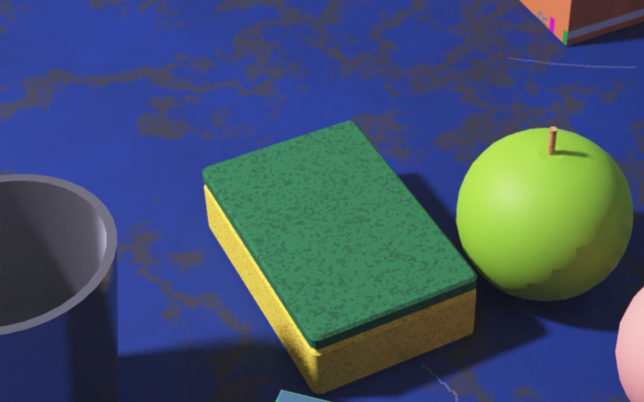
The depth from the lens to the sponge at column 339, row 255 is 452 mm.
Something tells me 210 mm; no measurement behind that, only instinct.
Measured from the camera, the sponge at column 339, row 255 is 452 mm away.
